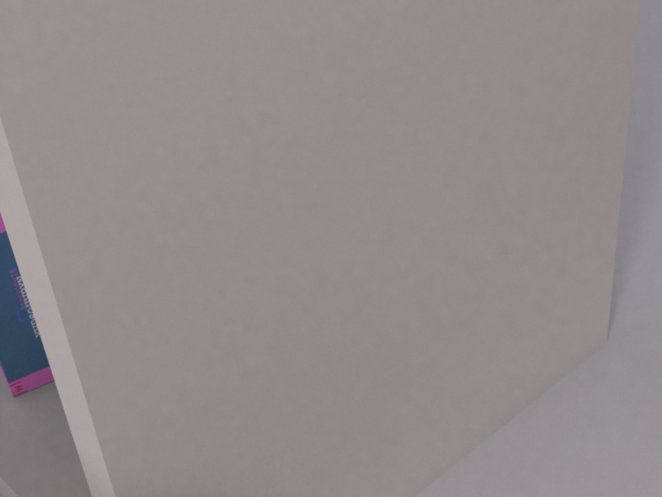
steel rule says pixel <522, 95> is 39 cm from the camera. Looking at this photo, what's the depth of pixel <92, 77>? About 28 cm
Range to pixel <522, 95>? 39 cm
